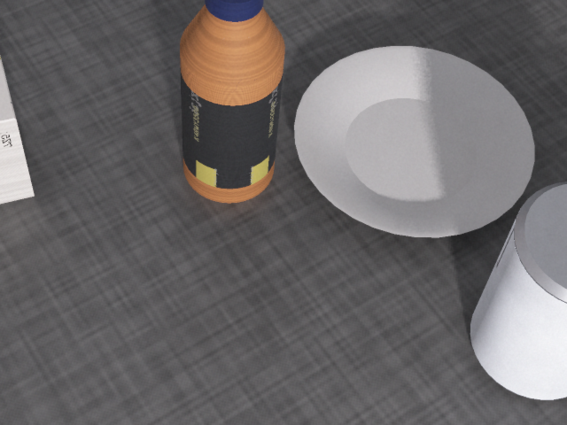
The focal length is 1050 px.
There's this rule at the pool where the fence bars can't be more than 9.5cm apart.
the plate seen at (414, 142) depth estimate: 66.4cm
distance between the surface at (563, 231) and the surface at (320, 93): 21.4cm
